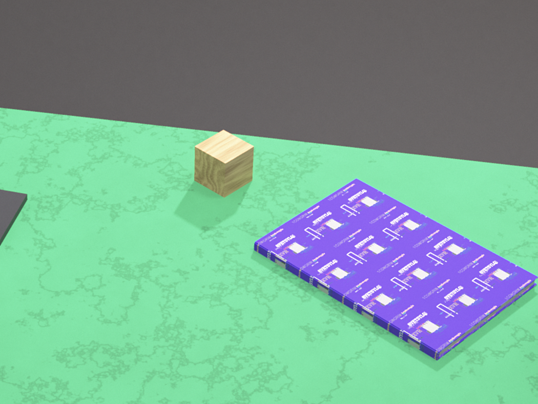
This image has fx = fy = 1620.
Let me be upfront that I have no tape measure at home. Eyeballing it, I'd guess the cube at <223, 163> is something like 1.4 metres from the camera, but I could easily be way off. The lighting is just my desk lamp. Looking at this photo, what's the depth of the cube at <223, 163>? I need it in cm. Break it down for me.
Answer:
Actual span ≈ 6.7 cm
Edge pixels: (194, 147), (252, 179)
Apparent span = √((252 - 194)² + (179 - 147)²) = 66 px
Depth = focal length · actual span / apparent span = 1620 · 6.7 / 66 = 164.5 cm
